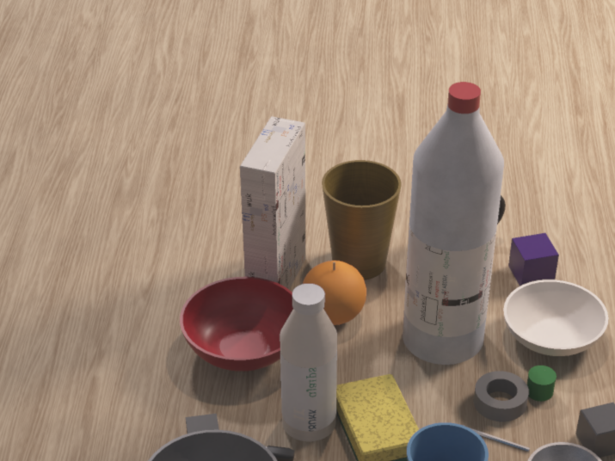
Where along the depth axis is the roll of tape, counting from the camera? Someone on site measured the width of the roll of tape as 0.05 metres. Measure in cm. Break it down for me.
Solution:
True span = 5.0 cm (as stated)
Opposite edges: (475, 392), (527, 400)
Span in the image = √((527 - 475)² + (400 - 392)²) = 53 px
Focal length ≈ 1360 px
Depth = focal length × true span / span in the image = 1360 × 5.0 / 53 = 128.3 cm
